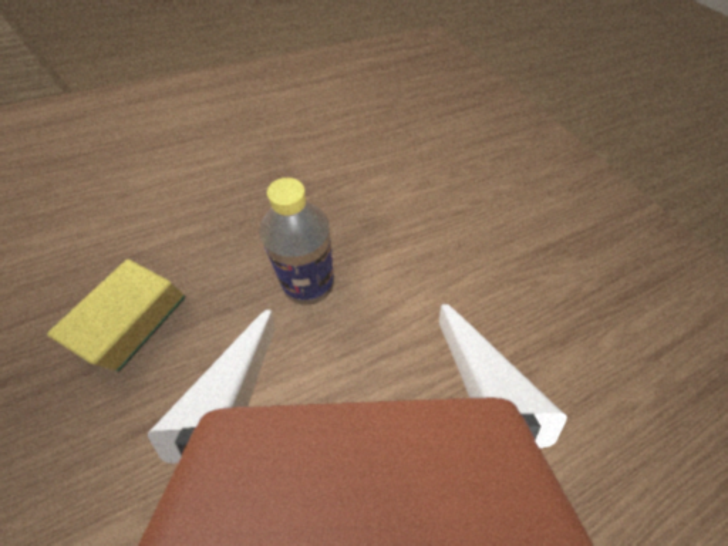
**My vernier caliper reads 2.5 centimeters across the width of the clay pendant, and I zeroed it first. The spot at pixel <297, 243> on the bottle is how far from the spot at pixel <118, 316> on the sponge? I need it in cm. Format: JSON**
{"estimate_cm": 21}

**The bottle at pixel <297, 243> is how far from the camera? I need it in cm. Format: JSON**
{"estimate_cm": 27}

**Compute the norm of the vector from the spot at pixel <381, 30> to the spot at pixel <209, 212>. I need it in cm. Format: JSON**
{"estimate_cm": 248}

